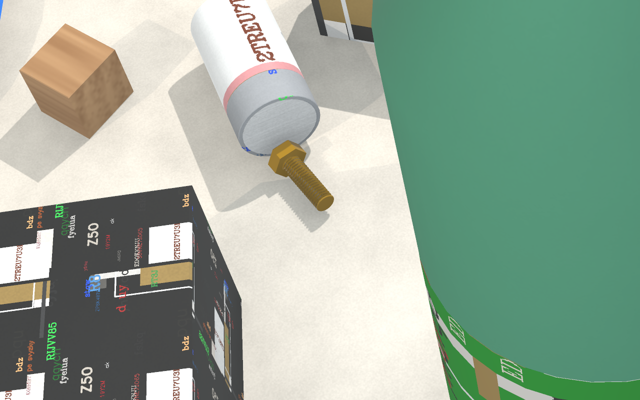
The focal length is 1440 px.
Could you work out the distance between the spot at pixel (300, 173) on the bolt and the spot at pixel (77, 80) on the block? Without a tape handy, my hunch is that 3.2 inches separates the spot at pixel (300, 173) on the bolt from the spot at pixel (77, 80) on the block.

approx. 3.8 inches

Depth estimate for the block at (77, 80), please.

approx. 22.1 inches

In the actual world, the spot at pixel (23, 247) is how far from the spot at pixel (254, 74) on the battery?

approx. 4.9 inches

